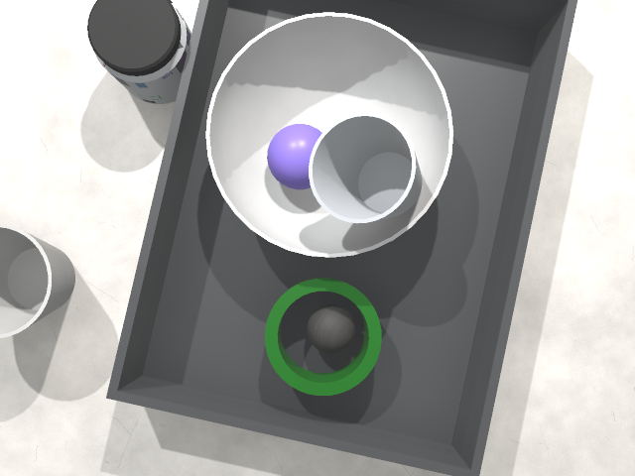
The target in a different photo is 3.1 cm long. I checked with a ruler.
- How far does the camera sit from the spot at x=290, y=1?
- 58.7 cm.
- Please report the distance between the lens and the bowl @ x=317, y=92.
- 57.5 cm.
